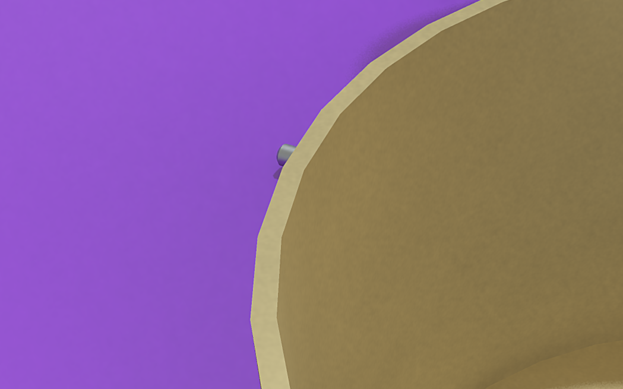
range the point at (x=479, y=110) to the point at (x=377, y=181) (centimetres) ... 2.8
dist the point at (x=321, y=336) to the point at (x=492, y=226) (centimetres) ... 5.7
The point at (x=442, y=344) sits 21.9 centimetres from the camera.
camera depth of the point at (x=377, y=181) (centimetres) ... 17.8
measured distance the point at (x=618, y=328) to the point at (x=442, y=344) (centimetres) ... 4.9
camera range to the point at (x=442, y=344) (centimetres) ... 21.9
